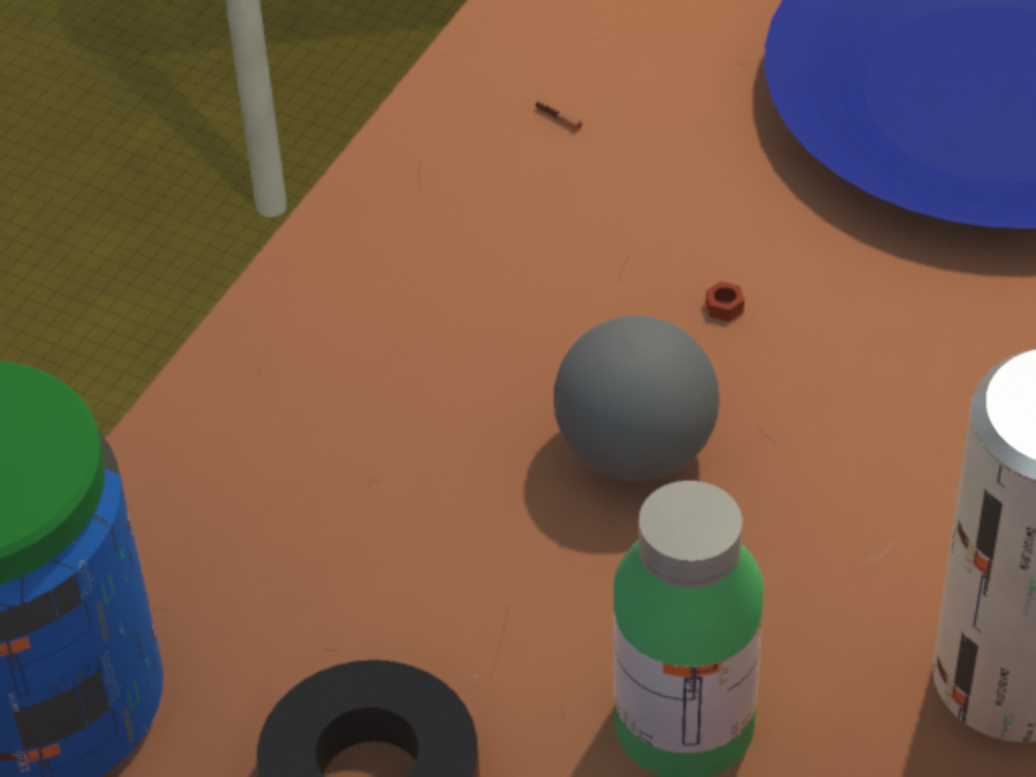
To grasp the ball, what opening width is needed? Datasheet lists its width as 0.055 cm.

About 0.055 m, going by the photo. Is 0.055 cm a typo?

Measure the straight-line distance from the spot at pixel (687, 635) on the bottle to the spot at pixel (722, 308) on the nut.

around 0.209 m

